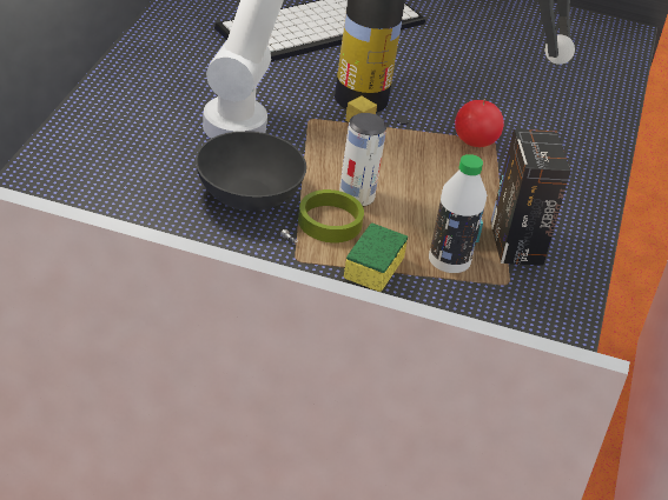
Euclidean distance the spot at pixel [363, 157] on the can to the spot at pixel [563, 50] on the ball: 1 ft
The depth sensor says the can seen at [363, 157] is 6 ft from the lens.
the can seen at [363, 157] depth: 6 ft
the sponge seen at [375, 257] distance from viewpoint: 6 ft
